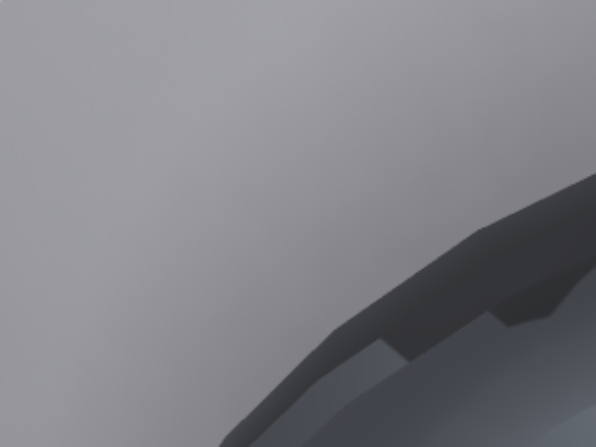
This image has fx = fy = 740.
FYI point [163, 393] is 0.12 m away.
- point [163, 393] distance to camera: 0.12 m
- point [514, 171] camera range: 0.107 m
